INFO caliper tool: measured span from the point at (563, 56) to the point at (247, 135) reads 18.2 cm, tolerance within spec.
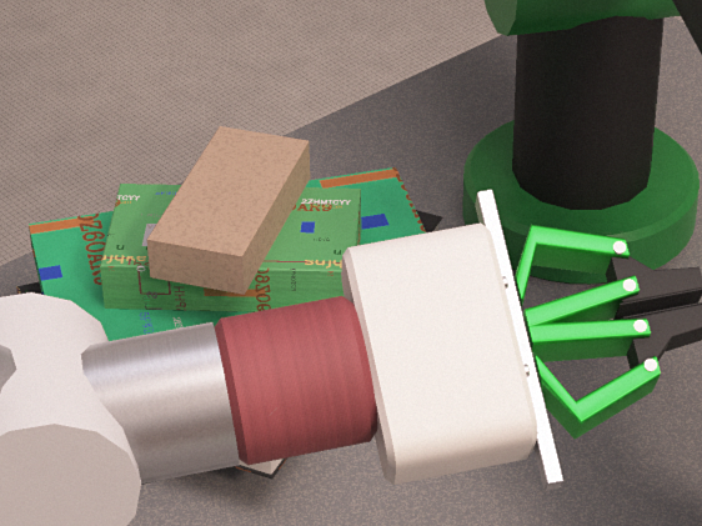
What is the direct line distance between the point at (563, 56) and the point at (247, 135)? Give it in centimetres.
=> 18.2
